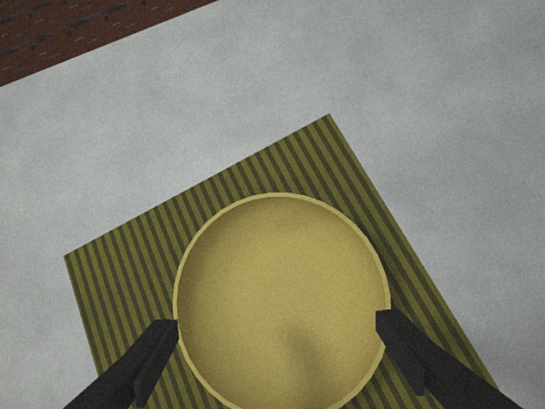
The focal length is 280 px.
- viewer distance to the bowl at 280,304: 22 cm
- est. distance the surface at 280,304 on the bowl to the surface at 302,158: 12.2 cm
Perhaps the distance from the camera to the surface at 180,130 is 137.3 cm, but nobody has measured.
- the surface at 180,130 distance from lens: 26.8 cm
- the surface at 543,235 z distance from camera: 20.4 cm
